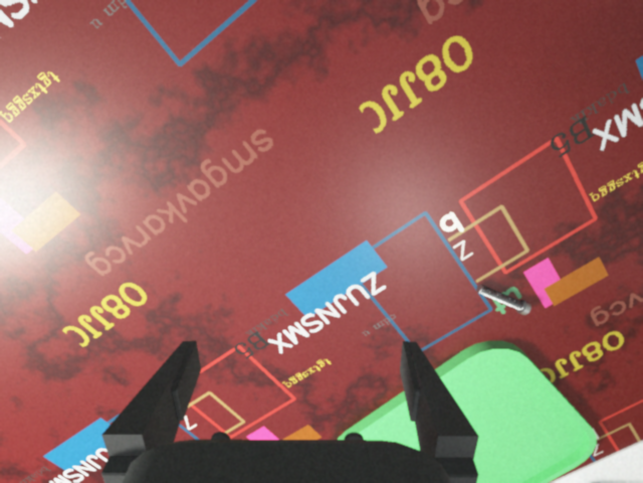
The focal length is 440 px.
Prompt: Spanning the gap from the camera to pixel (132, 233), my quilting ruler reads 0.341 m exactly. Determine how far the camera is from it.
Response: 0.341 m.

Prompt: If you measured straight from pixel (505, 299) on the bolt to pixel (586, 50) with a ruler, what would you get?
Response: 0.195 m.

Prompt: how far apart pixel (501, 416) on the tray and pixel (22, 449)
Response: 0.478 m.

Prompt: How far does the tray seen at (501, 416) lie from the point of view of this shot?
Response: 0.444 m.

